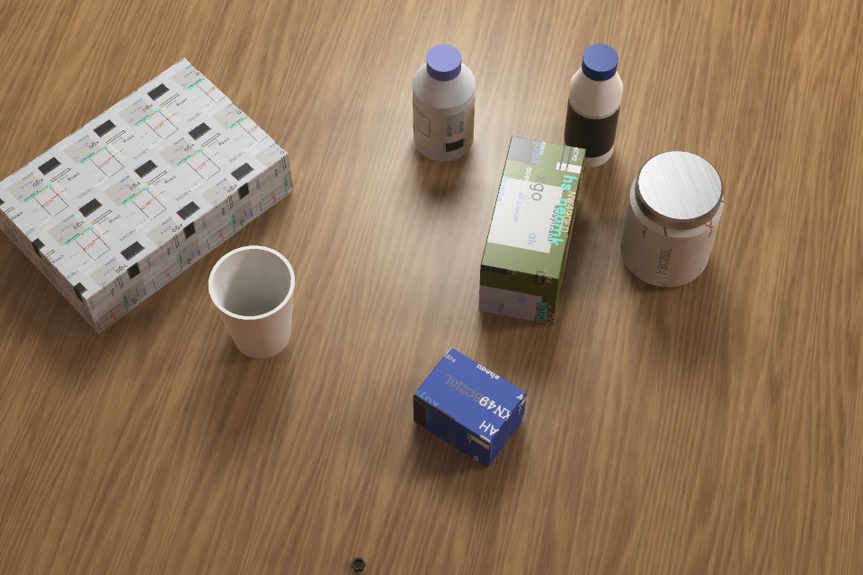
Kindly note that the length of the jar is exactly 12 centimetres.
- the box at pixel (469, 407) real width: 8 centimetres.
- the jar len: 12 centimetres.
